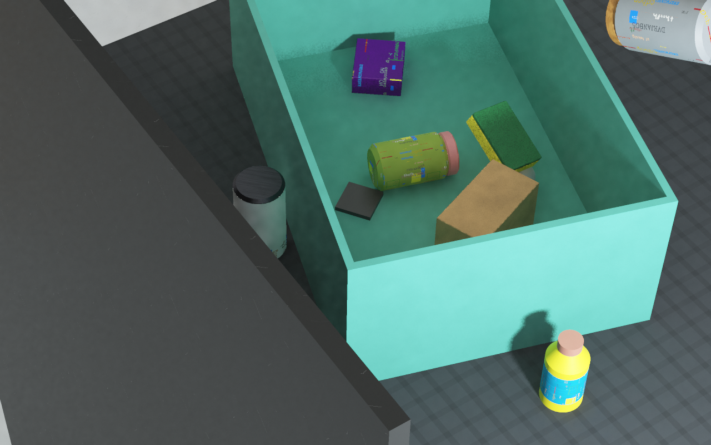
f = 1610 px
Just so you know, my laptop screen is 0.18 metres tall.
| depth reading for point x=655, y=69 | 2.35 metres |
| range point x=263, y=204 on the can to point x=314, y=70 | 0.39 metres |
